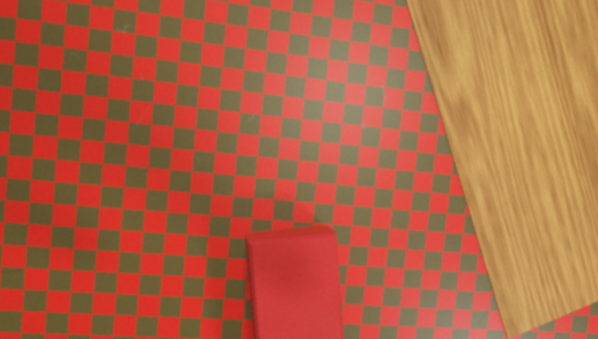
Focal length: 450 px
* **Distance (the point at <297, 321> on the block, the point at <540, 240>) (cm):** 11
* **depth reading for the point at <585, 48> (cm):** 20
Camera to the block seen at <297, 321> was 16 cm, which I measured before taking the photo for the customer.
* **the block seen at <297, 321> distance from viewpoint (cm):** 16
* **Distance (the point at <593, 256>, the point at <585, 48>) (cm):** 9
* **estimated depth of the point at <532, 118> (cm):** 19
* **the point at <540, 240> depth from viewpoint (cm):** 20
